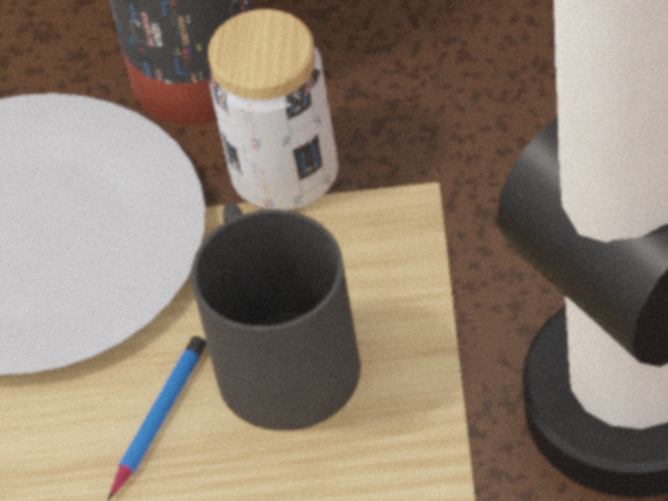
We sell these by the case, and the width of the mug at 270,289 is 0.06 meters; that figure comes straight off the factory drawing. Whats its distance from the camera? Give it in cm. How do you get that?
Real span = 6.0 cm (from the question)
Endpoints: (203, 327), (349, 301)
Span in pixels = √((349 − 203)² + (327 − 301)²) = 148 px
Focal length ≈ 2570 px
Depth = focal length × real span ÷ span in pixels = 2570 × 6.0 ÷ 148 = 104.2 cm
